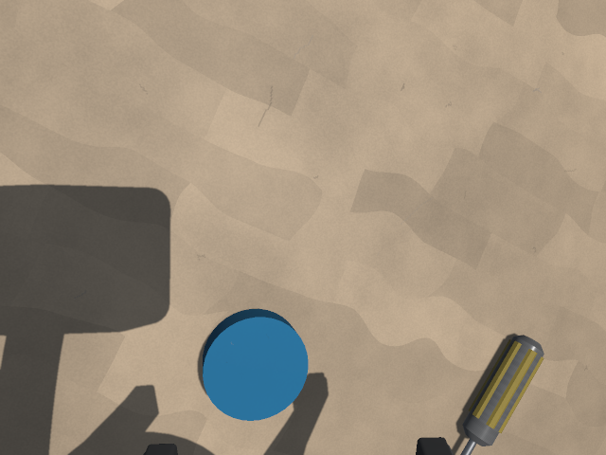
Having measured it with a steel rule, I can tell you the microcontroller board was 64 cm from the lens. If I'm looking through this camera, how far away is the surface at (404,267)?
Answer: 19 cm
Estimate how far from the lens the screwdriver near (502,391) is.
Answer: 19 cm
